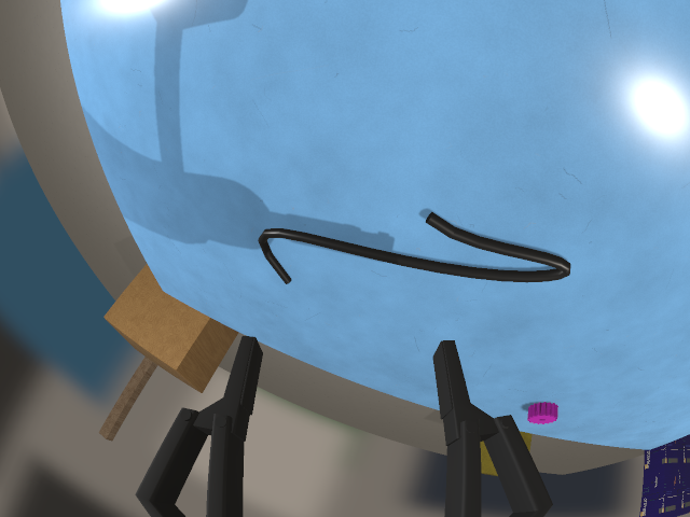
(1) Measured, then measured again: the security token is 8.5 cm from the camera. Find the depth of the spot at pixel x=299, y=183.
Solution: 16.8 cm.
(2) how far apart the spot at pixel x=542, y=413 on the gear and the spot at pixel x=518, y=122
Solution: 29.7 cm.
